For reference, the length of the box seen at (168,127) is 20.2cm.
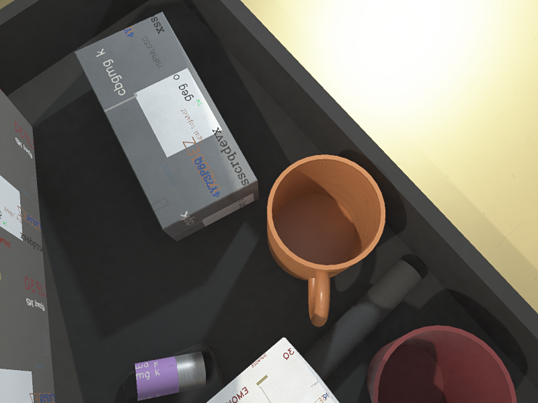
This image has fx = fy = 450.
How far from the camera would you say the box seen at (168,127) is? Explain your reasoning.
Physical size ≈ 20.2 cm, as given
Edges: (122, 30), (217, 220)
Apparent size = √((217 − 122)² + (220 − 30)²) = 212 px
Distance = focal length × physical size ÷ apparent size = 450 × 20.2 ÷ 212 = 42.9 cm
